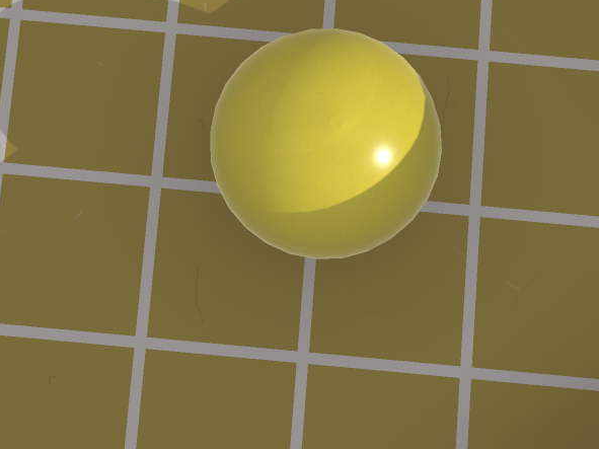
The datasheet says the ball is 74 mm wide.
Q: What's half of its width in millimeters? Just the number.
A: 37
